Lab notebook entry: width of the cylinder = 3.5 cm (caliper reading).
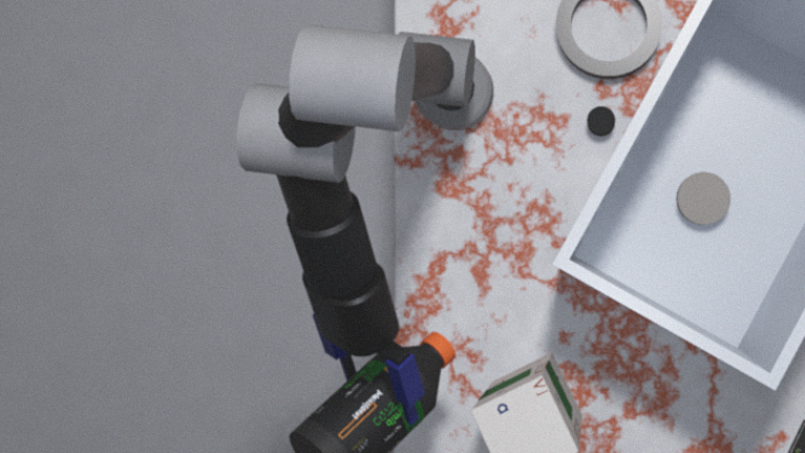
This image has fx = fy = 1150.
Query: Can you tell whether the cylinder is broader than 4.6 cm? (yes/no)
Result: No
